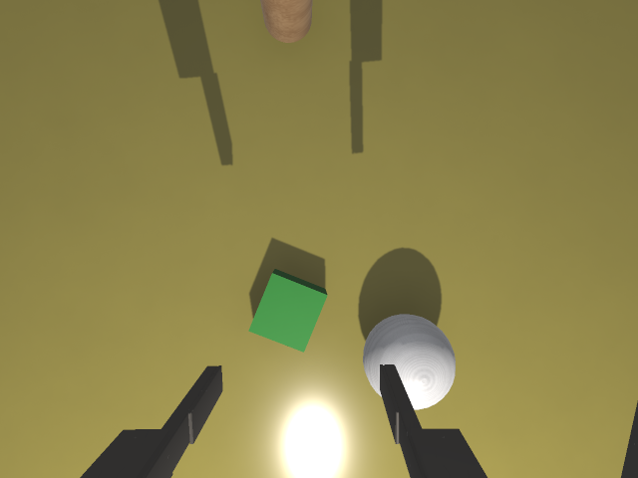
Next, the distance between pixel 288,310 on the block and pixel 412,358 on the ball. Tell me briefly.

~94 millimeters

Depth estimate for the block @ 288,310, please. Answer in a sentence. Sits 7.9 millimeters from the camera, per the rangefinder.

Roughly 246 millimeters. The 7.9 millimeters figure must have the wrong number or unit.

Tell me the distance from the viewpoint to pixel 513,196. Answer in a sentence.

It's 277 millimeters away.

